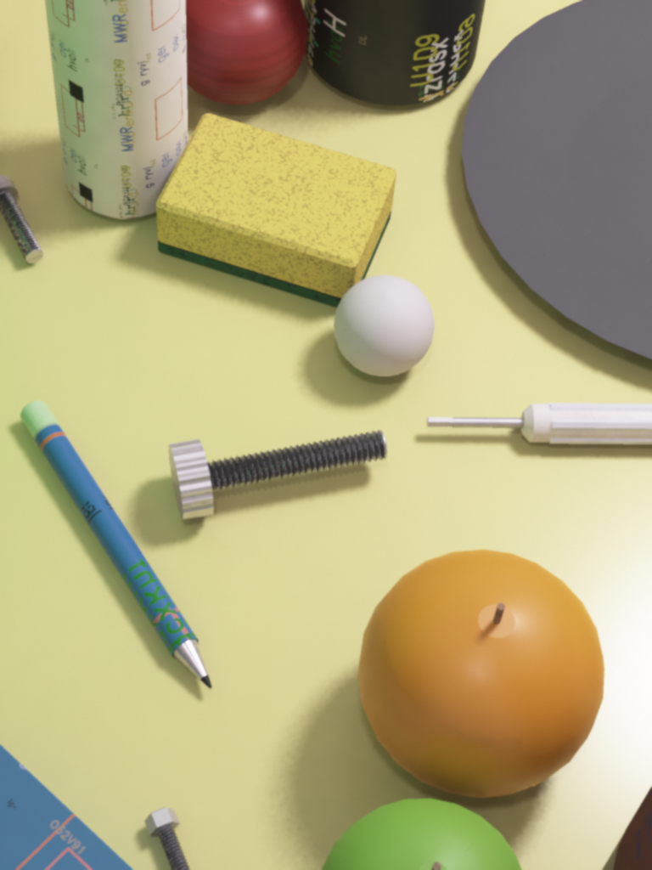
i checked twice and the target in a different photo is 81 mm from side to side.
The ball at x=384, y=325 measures 39 mm across.
